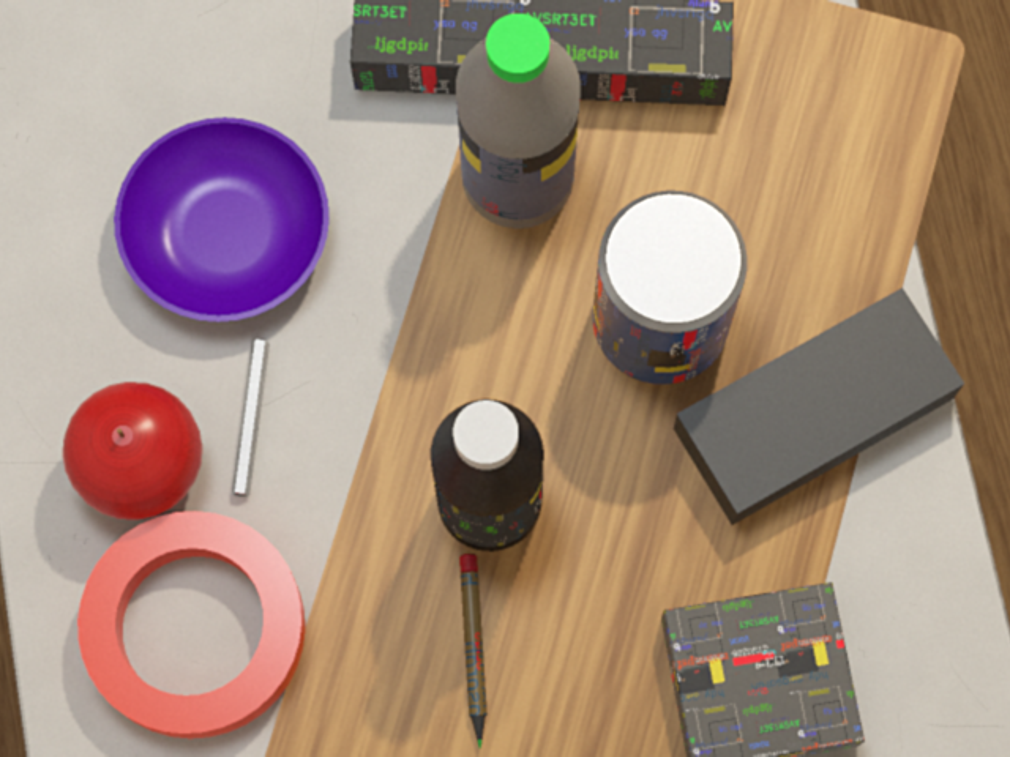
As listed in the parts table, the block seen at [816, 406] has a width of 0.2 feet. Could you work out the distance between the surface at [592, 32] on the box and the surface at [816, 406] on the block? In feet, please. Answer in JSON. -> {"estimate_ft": 0.7}
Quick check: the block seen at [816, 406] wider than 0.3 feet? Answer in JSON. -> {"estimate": false}
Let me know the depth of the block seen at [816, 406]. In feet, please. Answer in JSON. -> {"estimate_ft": 3.9}
